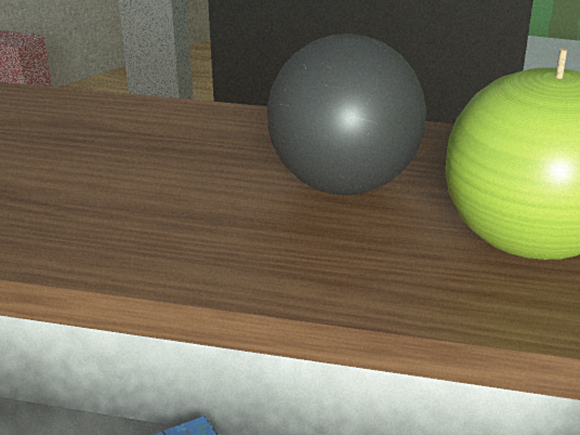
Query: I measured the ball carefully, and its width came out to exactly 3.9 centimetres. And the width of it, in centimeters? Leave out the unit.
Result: 3.9
